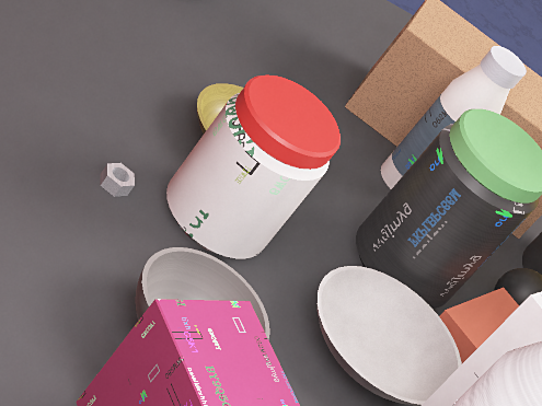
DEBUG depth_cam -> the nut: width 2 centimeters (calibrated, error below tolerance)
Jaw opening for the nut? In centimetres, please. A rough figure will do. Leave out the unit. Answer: 2
